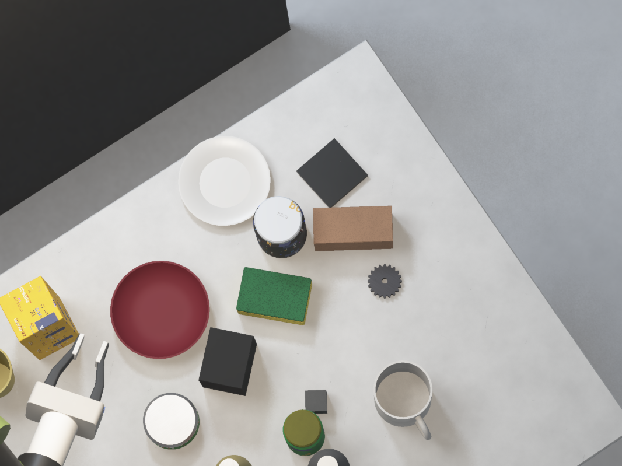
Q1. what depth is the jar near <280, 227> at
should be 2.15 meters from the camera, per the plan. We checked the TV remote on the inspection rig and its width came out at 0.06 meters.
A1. The jar near <280, 227> sits 3.35 meters from the camera.

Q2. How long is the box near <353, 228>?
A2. The true length of the box near <353, 228>, not its pixel size, is 0.12 meters.

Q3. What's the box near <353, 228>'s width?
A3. The box near <353, 228> measures 0.07 meters across.

